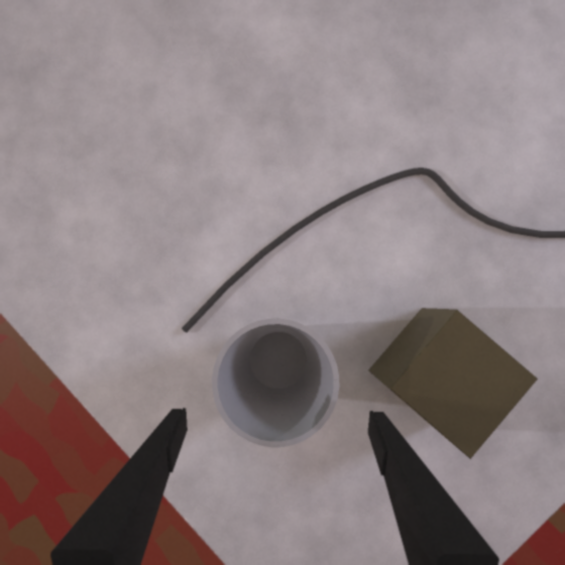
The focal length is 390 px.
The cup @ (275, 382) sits 286 mm from the camera.
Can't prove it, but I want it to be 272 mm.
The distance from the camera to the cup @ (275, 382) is 286 mm.
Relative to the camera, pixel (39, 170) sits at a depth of 300 mm.
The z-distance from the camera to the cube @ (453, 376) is 228 mm.
